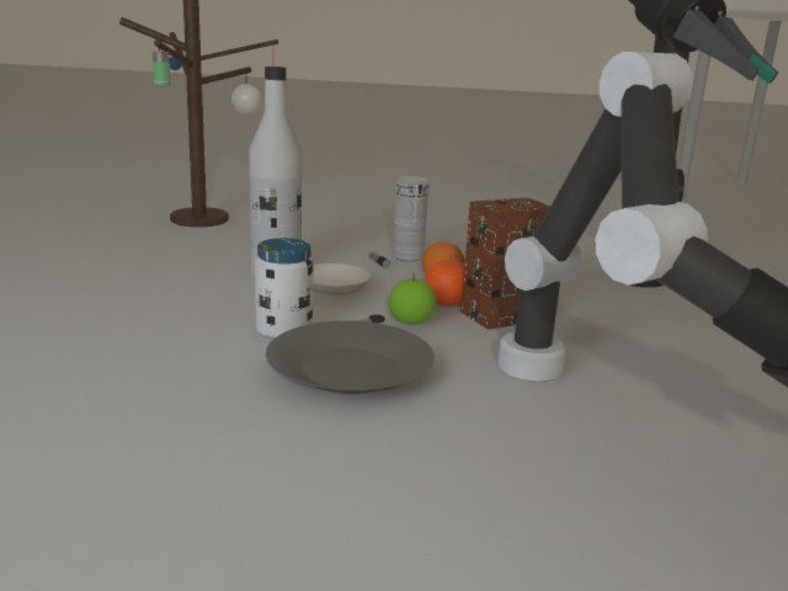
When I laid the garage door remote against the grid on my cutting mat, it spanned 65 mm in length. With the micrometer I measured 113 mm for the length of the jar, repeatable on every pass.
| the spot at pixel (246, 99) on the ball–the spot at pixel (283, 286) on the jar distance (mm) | 653 |
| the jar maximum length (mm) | 113 |
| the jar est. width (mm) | 66 |
